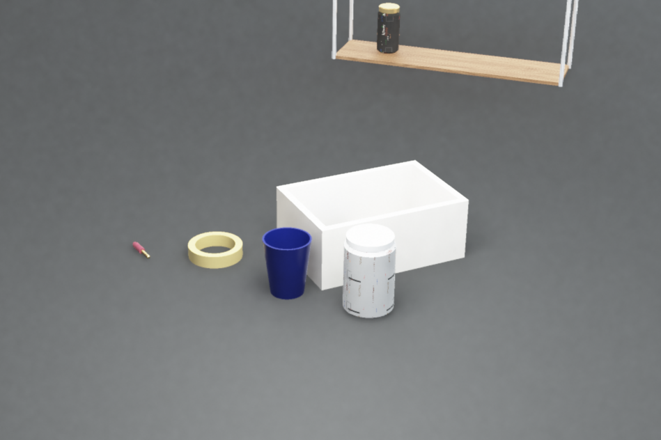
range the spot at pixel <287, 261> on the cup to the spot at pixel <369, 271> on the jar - 0.5 ft
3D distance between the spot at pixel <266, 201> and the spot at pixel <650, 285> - 2.6 ft
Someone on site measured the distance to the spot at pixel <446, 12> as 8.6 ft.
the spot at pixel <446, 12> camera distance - 8.6 ft
